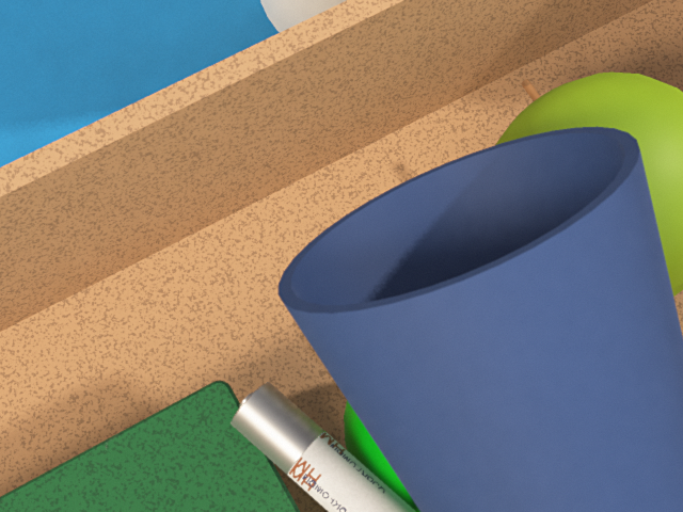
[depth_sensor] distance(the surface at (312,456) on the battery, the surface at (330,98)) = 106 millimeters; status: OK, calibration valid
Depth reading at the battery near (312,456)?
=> 318 millimeters
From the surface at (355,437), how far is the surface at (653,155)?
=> 104 millimeters
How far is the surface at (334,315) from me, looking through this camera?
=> 243 millimeters
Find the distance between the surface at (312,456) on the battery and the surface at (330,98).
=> 106 millimeters
